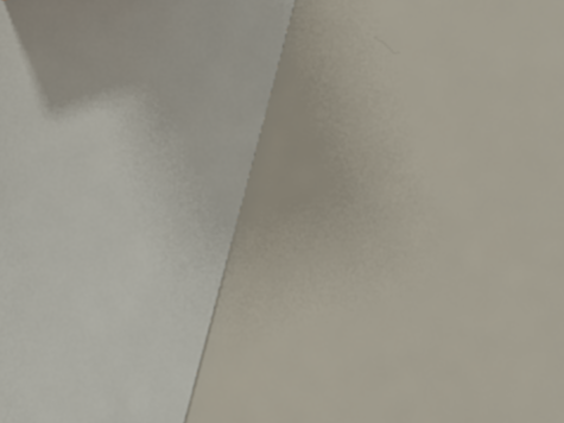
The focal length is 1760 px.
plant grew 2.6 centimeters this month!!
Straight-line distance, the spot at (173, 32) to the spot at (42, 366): 7.4 centimeters.
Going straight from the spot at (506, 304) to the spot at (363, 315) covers 2.9 centimeters.
